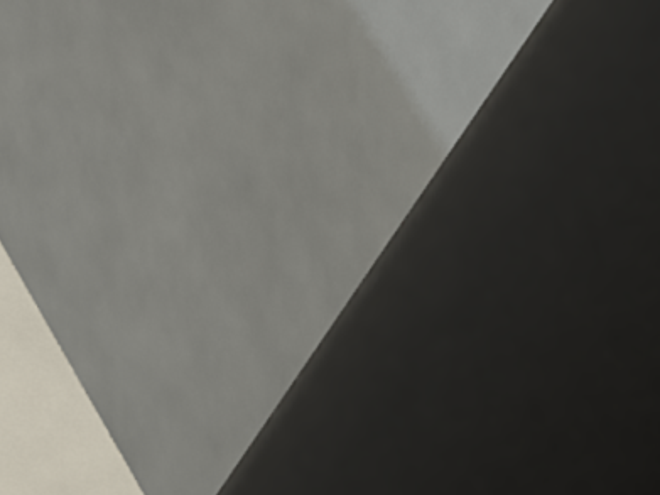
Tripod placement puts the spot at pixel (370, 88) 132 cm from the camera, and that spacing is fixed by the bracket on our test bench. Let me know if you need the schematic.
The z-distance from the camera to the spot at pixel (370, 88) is 132 cm.
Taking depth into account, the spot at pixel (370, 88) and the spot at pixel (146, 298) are 17 cm apart.
